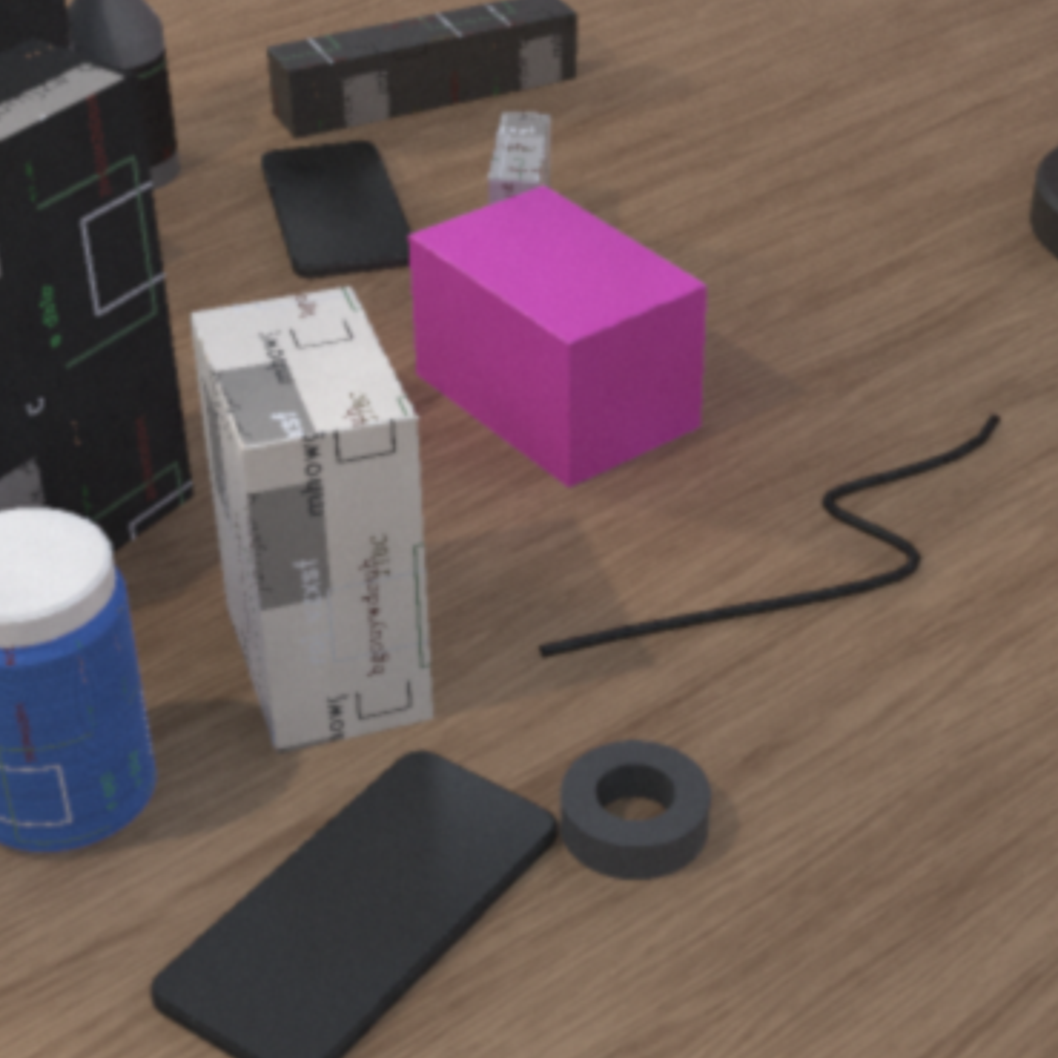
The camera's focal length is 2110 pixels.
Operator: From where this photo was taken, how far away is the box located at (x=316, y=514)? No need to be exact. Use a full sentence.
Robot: The distance from the camera to the box located at (x=316, y=514) is 0.81 m.
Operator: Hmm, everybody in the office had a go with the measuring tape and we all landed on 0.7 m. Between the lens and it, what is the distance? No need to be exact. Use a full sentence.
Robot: Along the camera's viewing axis, the box located at (x=316, y=514) is 0.7 m out.
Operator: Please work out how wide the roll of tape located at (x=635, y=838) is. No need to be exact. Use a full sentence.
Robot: For the roll of tape located at (x=635, y=838), the width is 0.05 m.
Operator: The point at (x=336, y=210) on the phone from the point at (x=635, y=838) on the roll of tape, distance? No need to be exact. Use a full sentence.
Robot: Between the point at (x=336, y=210) on the phone and the point at (x=635, y=838) on the roll of tape, the distance is 0.47 m.
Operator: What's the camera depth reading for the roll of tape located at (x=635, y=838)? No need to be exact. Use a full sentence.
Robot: The camera is separated from the roll of tape located at (x=635, y=838) by 0.7 m.
